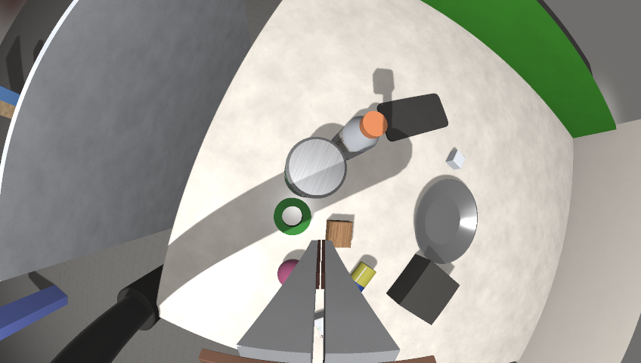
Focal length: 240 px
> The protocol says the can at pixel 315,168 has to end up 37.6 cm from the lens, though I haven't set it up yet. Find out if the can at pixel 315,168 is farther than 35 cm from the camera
No
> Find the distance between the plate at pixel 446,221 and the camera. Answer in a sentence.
Along the camera's viewing axis, the plate at pixel 446,221 is 42.3 cm out.
